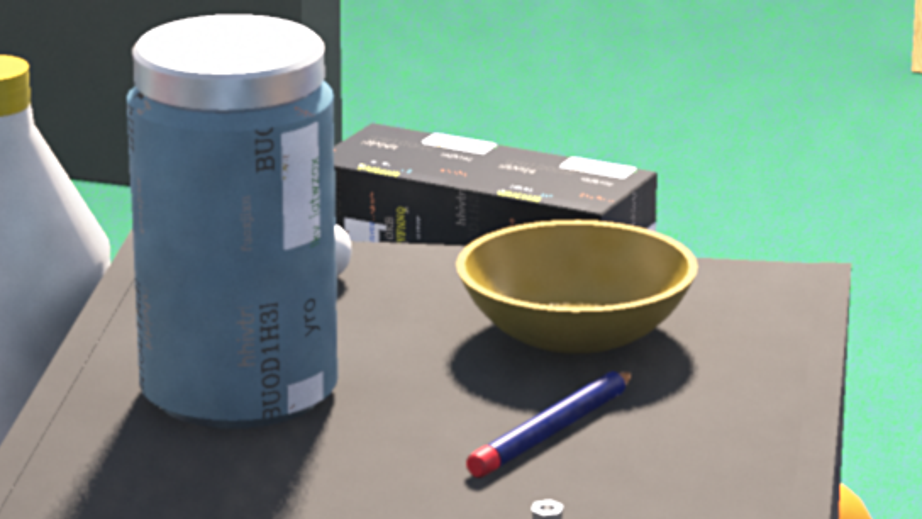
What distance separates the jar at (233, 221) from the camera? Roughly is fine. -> Approximately 123 cm.
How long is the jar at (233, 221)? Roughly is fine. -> Approximately 15 cm.
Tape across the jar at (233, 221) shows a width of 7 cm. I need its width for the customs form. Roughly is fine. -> 7 cm
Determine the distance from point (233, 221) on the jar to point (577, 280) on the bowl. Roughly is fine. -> Straight line: 19 cm.
